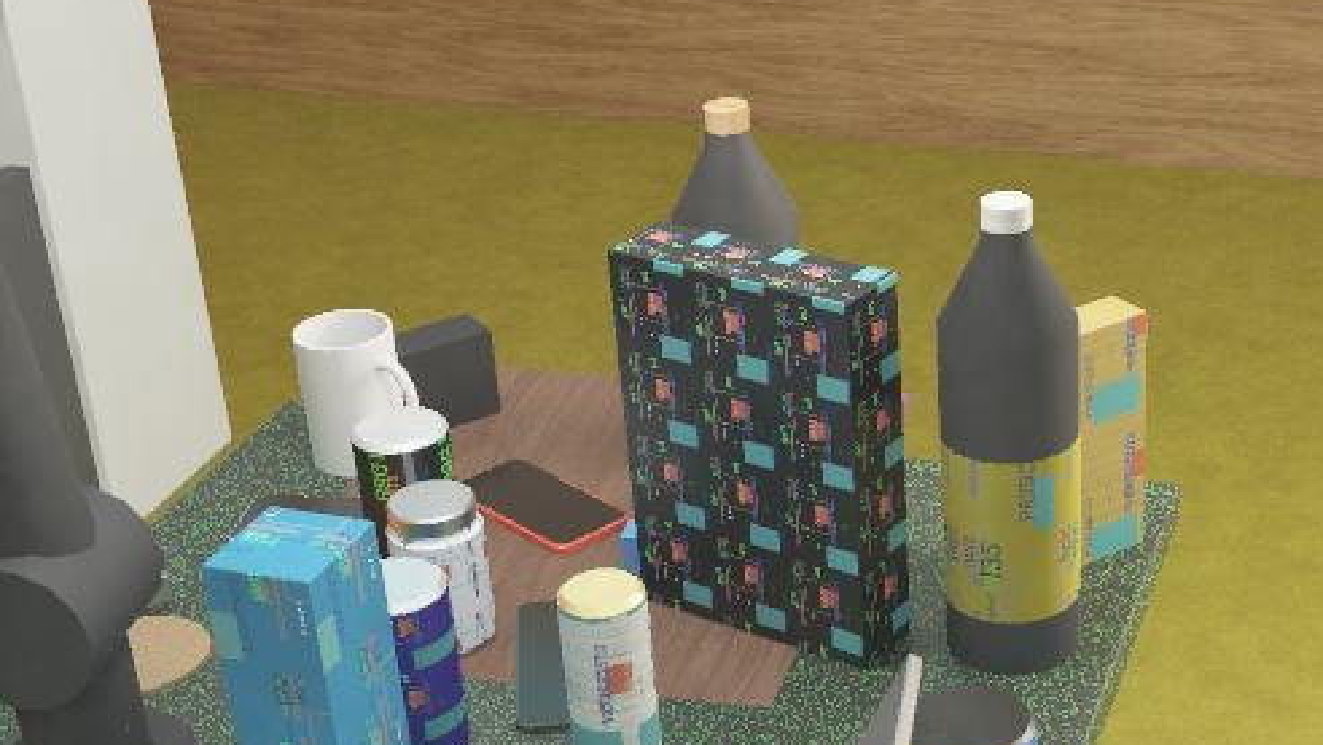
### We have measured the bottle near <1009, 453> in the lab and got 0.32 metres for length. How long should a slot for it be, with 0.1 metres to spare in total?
0.42 metres

